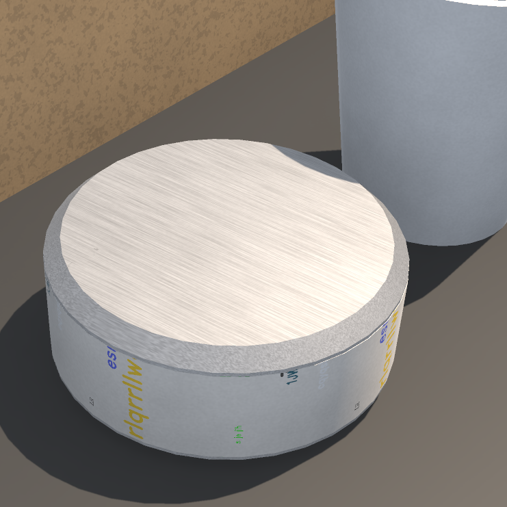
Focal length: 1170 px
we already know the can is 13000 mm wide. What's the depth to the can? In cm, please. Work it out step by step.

13000 mm can't be right, so I'll go by the picture.
Actual size ≈ 8.0 cm
Edge pixels: (47, 299), (404, 299)
Size in the image = 404 − 47 = 357 px
Distance = focal length × actual size / size in the image = 1170 × 8.0 / 357 = 26.2 cm
